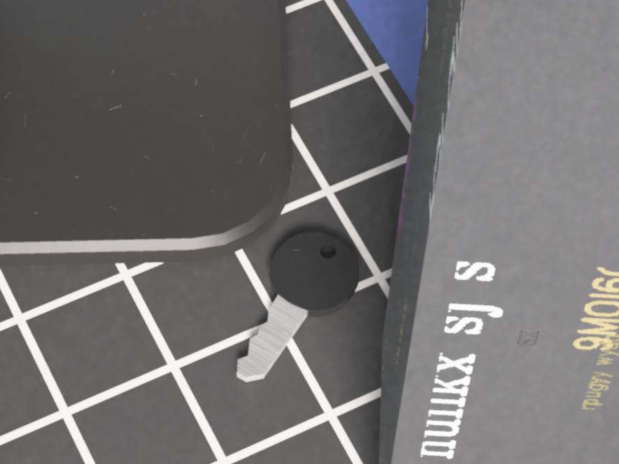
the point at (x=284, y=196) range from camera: 48 cm
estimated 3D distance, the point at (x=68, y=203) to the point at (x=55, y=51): 4.7 cm
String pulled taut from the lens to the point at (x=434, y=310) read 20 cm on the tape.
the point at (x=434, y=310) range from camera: 20 cm
